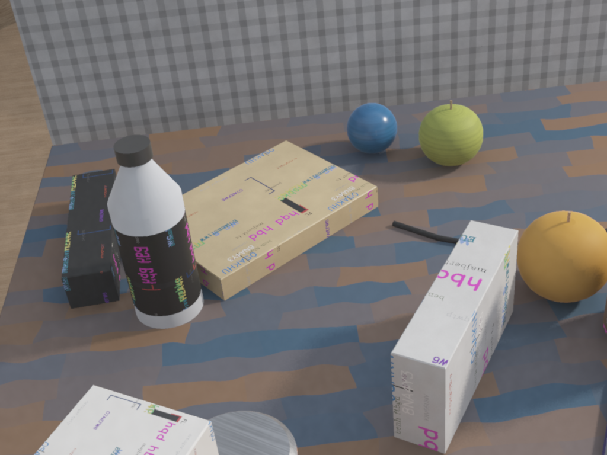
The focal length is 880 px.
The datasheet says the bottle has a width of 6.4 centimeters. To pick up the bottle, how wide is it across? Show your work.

Physical size = 6.4 cm (given)
So the width is 6.4 cm.
